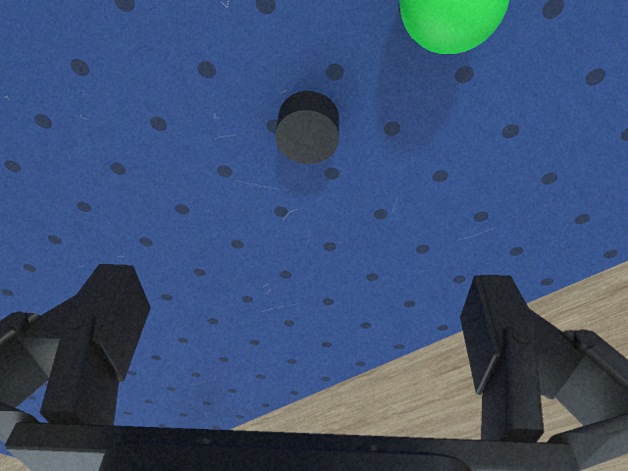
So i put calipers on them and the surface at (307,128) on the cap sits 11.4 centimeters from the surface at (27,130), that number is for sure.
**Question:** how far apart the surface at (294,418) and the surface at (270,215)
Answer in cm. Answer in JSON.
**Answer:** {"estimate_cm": 166.8}

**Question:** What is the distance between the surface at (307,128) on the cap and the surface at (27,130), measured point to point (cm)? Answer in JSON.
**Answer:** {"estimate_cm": 11.4}

